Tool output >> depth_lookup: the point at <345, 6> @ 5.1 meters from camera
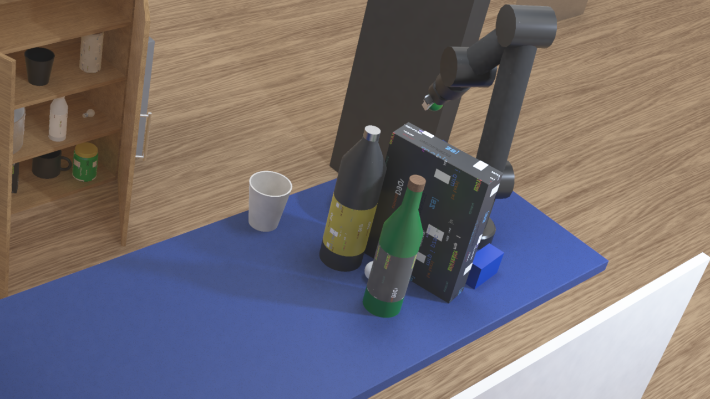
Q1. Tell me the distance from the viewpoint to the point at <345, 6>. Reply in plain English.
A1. From what you told me, 5.1 meters.

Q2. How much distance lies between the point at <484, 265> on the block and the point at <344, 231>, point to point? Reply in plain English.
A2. It comes to 0.29 meters.

